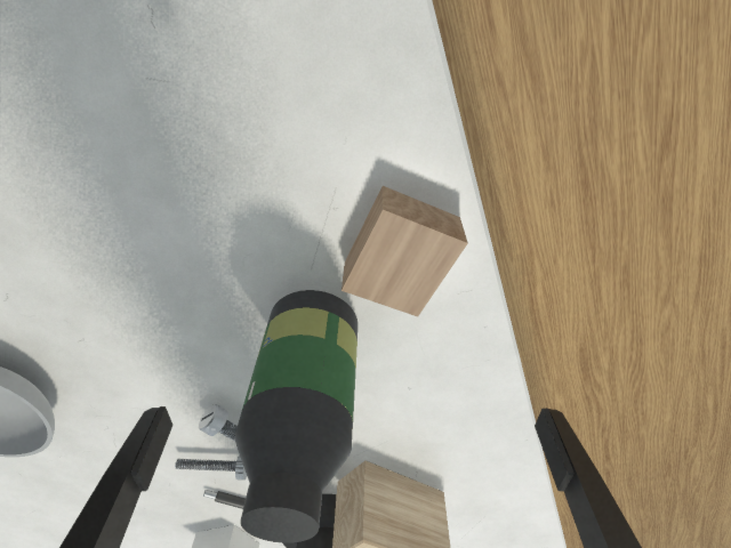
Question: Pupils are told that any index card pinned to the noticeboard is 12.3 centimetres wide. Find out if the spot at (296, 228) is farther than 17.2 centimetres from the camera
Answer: Yes.

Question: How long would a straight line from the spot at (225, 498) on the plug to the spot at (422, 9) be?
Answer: 38.5 centimetres.

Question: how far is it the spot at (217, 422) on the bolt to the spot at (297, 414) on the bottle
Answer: 14 centimetres.

